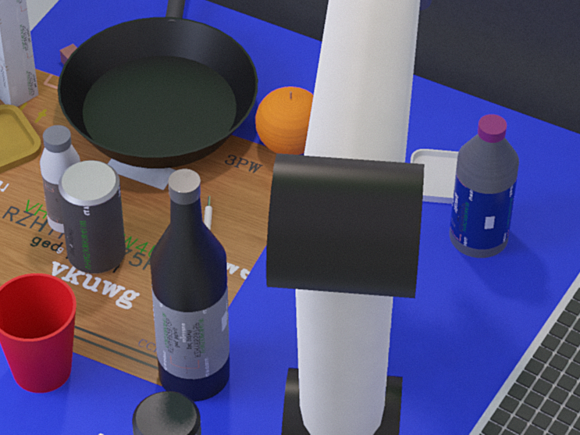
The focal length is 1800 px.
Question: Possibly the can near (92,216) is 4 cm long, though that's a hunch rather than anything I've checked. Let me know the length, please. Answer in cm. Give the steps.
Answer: Distance from the camera: about 197.3 cm
Opposite edges: (87, 160), (97, 273)
Span in the image = sqrt((97 - 87)^2 + (273 - 160)^2) = 113 px
Physical span = distance from the camera * span in the image / focal length = 197.3 * 113 / 1800 = 12.4 cm
